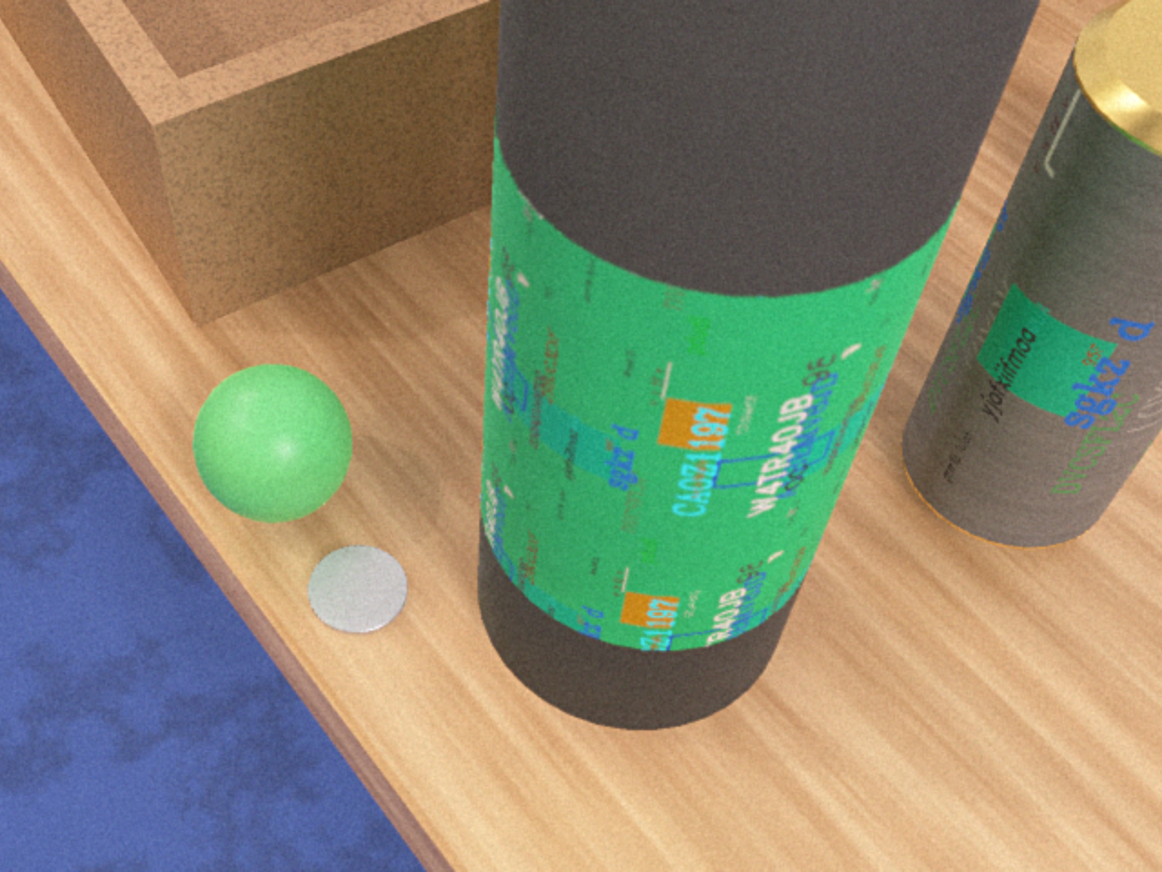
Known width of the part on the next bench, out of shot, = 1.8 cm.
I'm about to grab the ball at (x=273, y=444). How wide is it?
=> Approximately 3.8 cm.
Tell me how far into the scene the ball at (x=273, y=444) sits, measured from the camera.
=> Around 33.1 cm.
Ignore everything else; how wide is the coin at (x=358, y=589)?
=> Roughly 2.5 cm.
